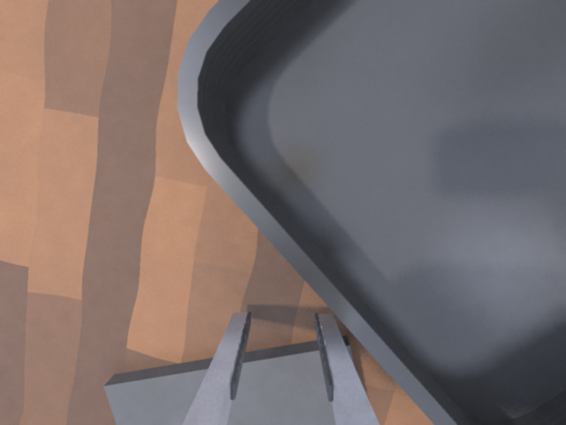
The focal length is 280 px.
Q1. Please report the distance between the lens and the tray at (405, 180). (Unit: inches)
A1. 4.3 inches

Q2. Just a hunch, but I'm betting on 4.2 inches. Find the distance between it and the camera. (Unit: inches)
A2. 4.3 inches

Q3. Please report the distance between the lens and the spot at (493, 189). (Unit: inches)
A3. 4.3 inches

